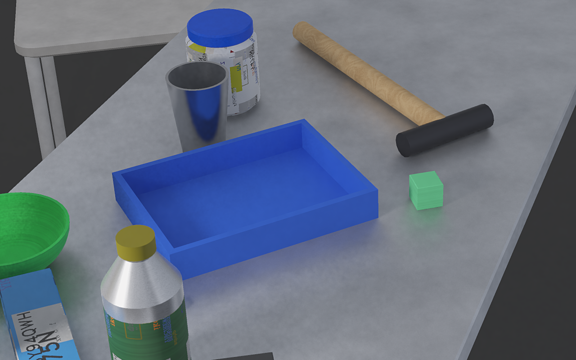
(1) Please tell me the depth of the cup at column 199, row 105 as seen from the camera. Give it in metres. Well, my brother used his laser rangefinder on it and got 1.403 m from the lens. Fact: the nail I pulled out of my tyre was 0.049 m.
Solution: Depth: 1.403 m.
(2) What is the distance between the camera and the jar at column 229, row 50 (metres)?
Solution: The camera is 1.485 m from the jar at column 229, row 50.
